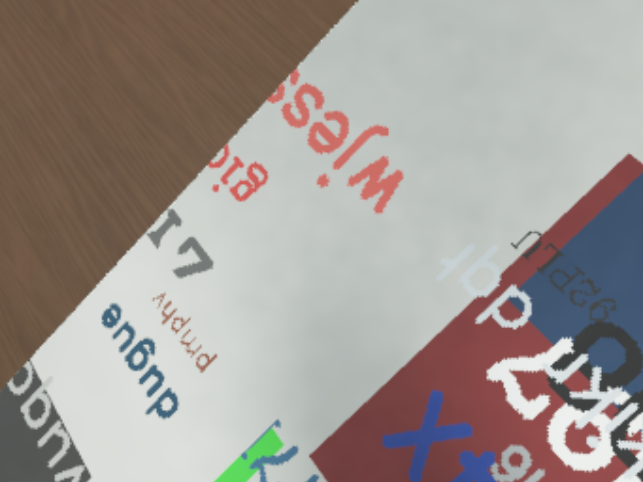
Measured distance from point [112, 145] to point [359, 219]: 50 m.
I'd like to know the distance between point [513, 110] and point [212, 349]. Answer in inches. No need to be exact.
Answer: 5 inches
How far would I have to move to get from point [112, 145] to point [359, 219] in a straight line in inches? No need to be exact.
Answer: It looks closer to 50 inches, so I'd double-check that 50 m.
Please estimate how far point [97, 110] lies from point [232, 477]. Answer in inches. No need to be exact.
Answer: 53 inches
